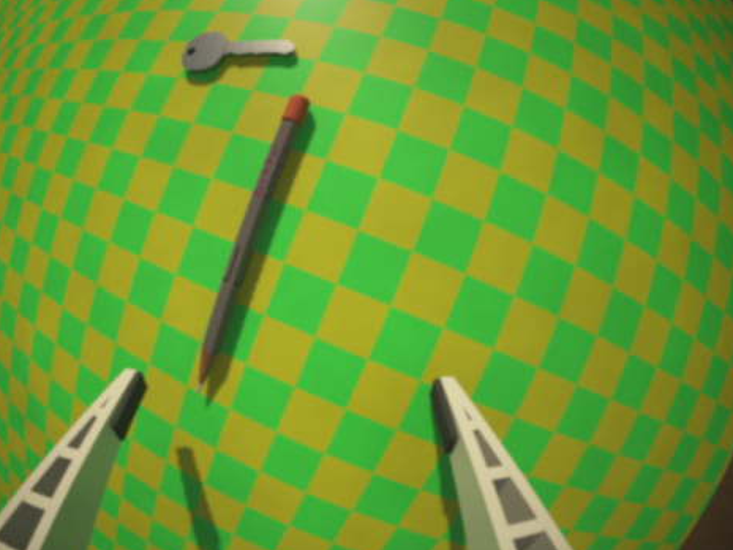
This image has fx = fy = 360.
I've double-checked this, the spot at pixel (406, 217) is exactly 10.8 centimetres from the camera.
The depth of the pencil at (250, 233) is 10.3 centimetres.
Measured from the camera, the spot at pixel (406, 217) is 10.8 centimetres away.
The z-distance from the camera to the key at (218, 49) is 10.9 centimetres.
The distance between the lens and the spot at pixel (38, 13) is 12.1 centimetres.
